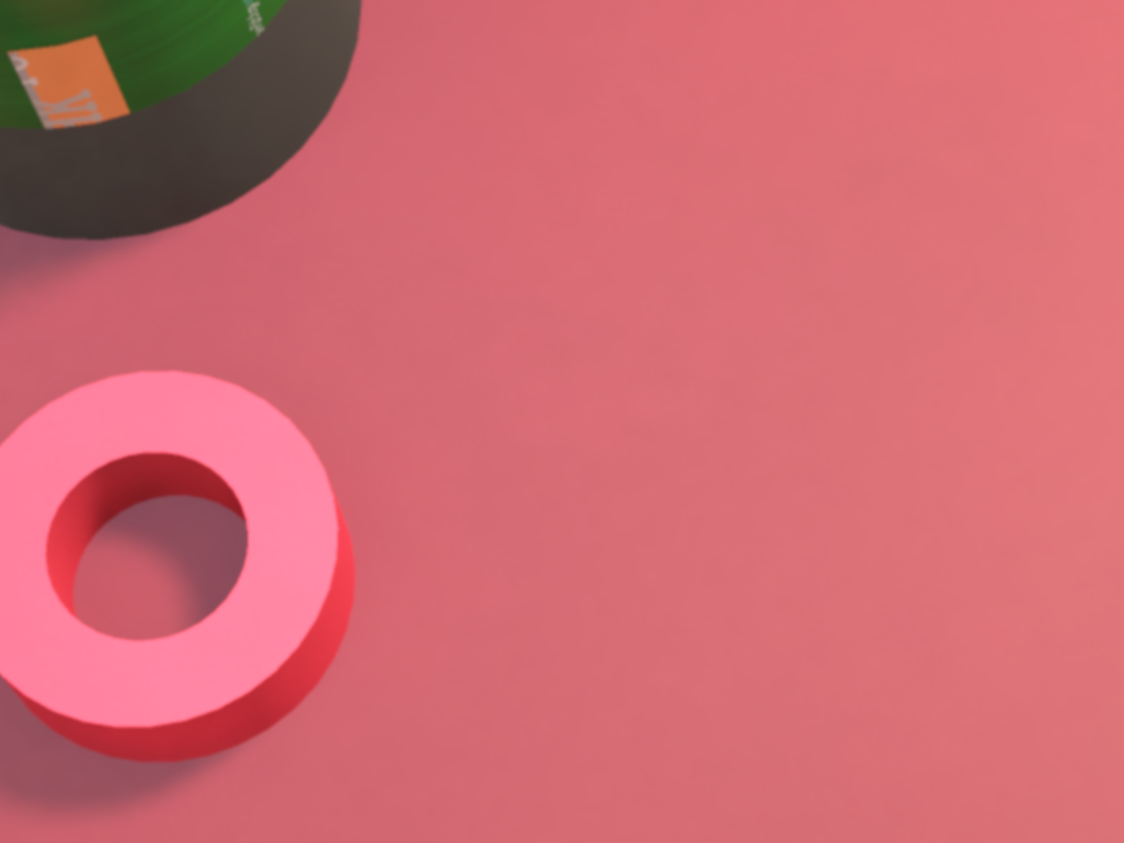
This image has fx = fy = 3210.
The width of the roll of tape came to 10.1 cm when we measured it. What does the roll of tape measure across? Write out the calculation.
Physical size = 10.1 cm (from the question)
Answer: 10.1 cm
